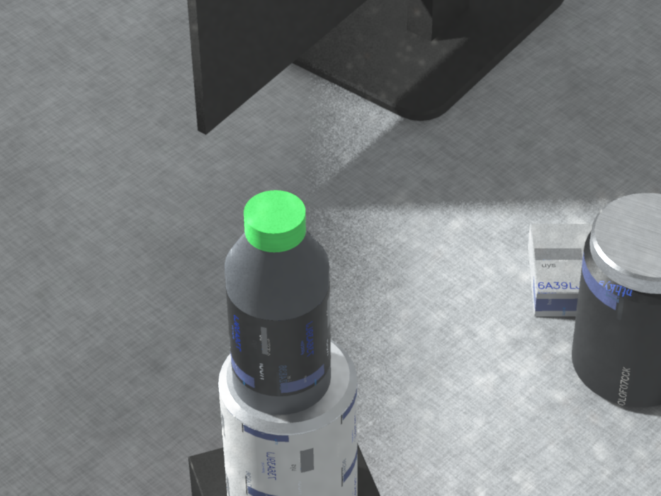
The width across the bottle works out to 2 in.
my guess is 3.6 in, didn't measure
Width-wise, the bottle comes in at 2 in.
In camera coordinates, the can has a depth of 39.9 in.
